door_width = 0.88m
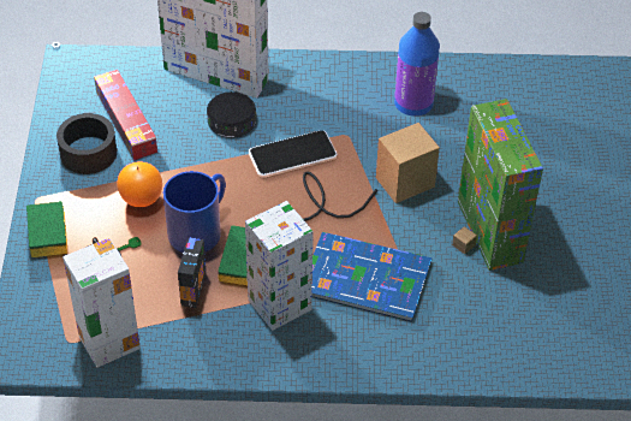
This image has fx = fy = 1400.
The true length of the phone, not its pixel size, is 0.14m.
